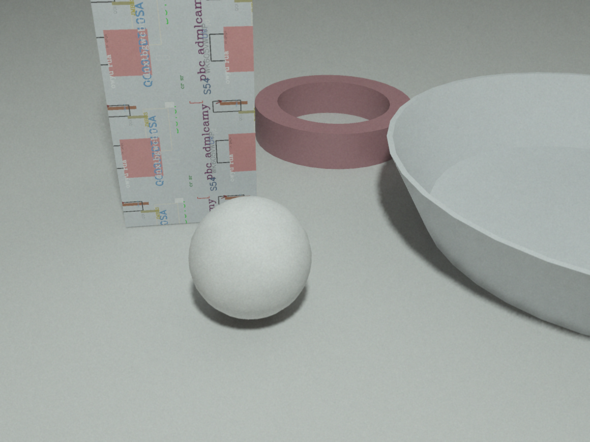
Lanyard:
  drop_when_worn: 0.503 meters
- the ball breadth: 0.05 meters
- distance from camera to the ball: 0.241 meters
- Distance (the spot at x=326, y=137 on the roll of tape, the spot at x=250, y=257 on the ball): 0.159 meters
